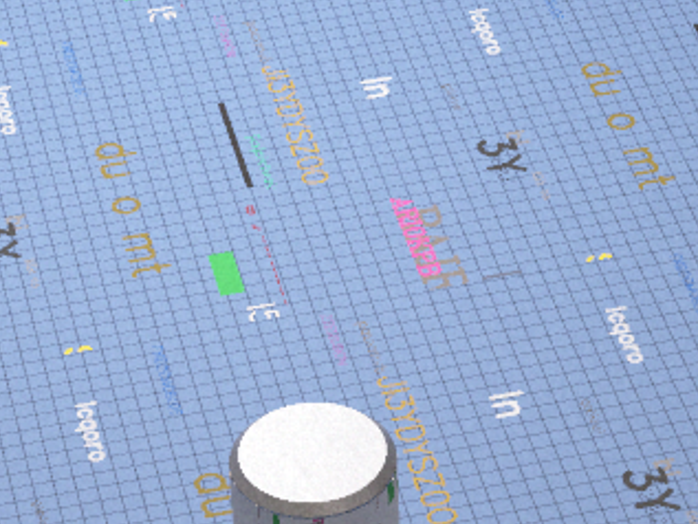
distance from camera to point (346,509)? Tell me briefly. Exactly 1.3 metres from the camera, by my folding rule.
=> In camera coordinates, point (346,509) has a depth of 1.3 metres.
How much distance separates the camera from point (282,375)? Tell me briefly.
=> The camera depth at point (282,375) is 1.54 metres.
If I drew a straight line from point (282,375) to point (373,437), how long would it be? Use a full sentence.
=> A string stretched from point (282,375) to point (373,437) would measure 0.22 metres.
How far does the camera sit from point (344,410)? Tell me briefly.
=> The camera depth at point (344,410) is 1.34 metres.
